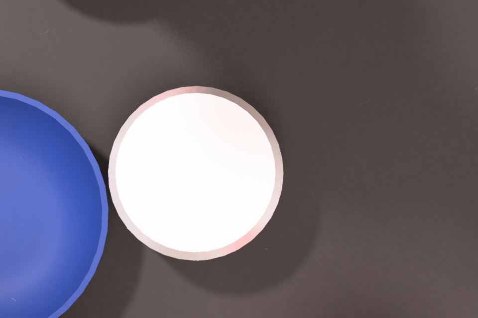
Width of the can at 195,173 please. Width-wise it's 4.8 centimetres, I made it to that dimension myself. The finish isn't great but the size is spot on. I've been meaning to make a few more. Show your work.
Actual span ≈ 4.8 cm (your figure)
No estimate is needed, so the answer is 4.8 cm.
